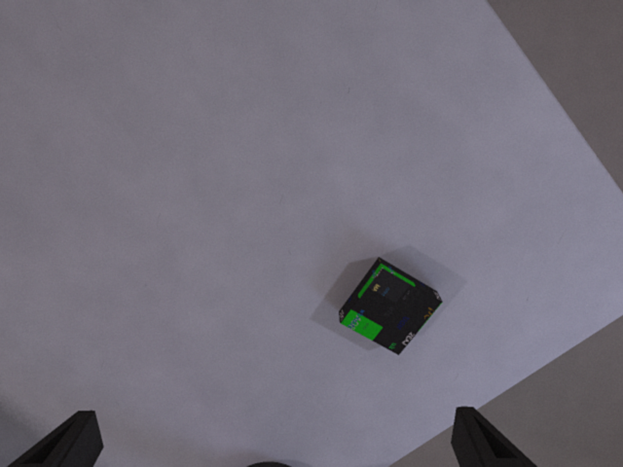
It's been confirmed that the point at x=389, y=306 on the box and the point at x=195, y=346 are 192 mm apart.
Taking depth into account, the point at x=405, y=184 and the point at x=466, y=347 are 175 mm apart.
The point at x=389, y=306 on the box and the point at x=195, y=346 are 192 mm apart.
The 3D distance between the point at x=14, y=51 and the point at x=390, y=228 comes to 326 mm.
